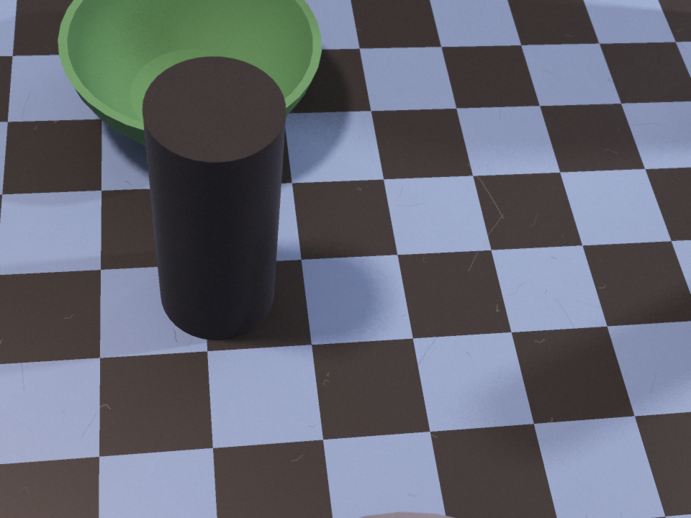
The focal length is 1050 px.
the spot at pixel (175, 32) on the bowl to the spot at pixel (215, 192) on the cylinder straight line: 5.7 inches
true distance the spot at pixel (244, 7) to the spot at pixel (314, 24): 1.4 inches
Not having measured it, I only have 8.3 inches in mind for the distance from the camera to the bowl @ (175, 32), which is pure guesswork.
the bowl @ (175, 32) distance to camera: 15.4 inches
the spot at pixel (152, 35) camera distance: 15.3 inches
